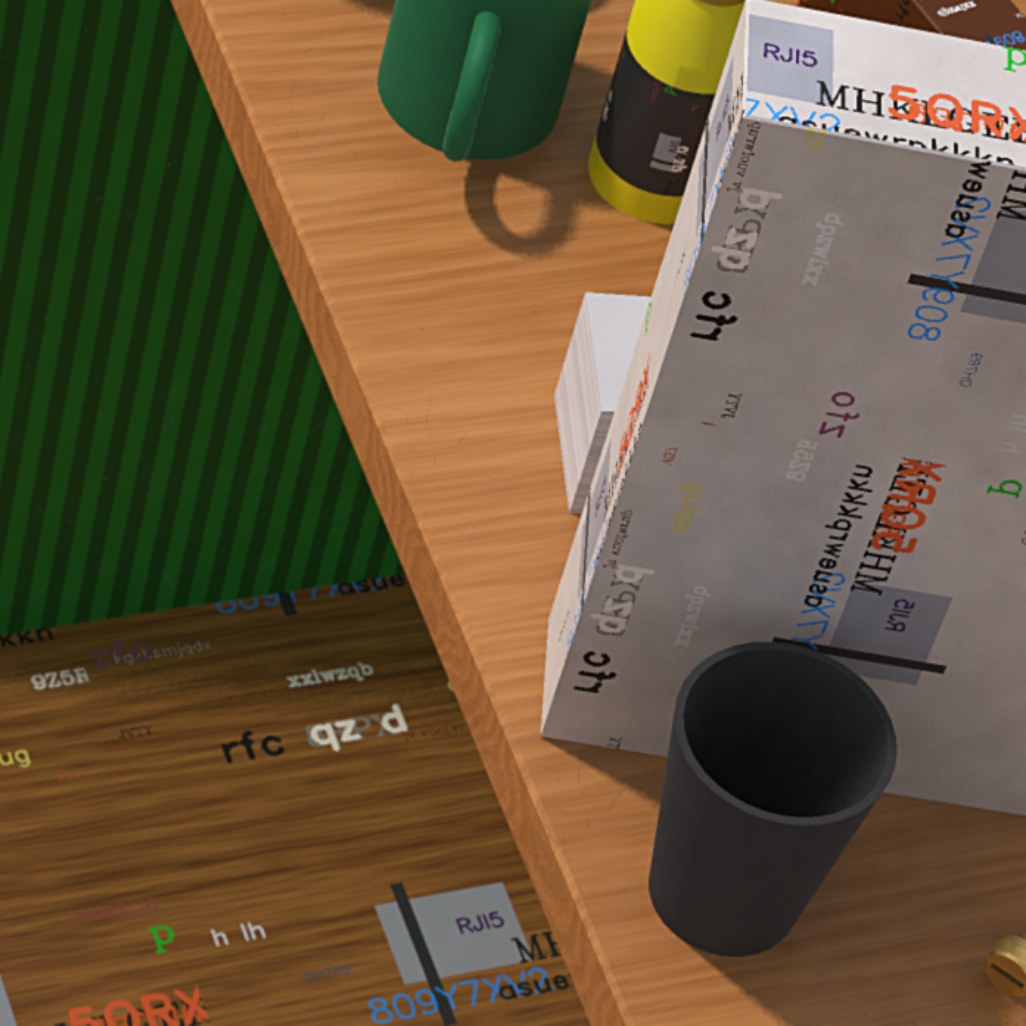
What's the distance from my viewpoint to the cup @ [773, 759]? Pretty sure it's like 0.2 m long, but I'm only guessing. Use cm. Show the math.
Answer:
Physical size ≈ 10.4 cm
Edges: (661, 919), (834, 660)
Size in the image = sqrt((834 - 661)^2 + (919 - 660)^2) = 311 px
Focal length ≈ 4670 px
Depth = focal length * physical size / size in the image = 4670 * 10.4 / 311 = 156.2 cm
